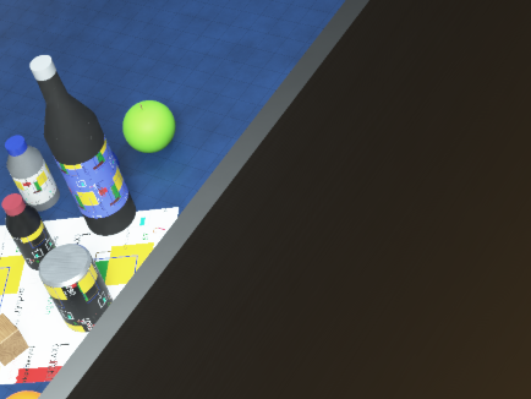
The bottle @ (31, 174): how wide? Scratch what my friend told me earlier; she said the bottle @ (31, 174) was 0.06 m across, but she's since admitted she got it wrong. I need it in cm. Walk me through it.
Depth ≈ 174.5 cm
Opposite edges: (13, 181), (45, 165)
Apparent span = sqrt((45 - 13)^2 + (181 - 165)^2) = 36 px
Focal length ≈ 1190 px
Physical span = depth * apparent span / focal length = 174.5 * 36 / 1190 = 5.3 cm
